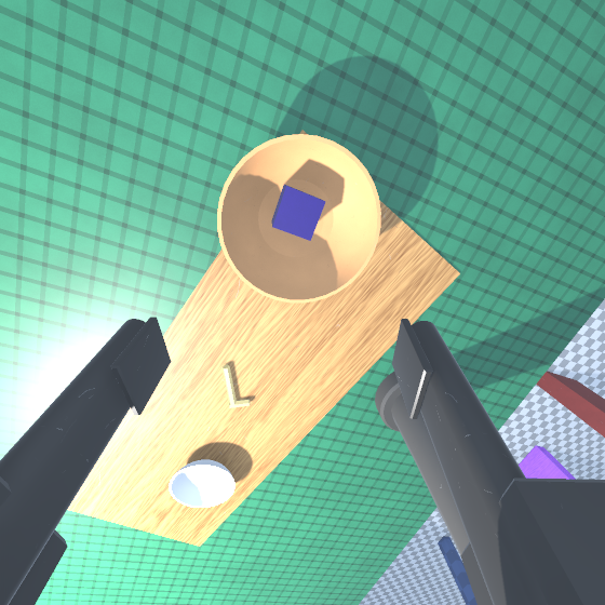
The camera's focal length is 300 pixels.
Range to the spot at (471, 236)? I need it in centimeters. 29.7 cm.
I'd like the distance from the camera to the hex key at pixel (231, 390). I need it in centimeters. 32.8 cm.
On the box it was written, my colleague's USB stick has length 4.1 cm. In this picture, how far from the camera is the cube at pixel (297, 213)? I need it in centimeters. 23 cm.
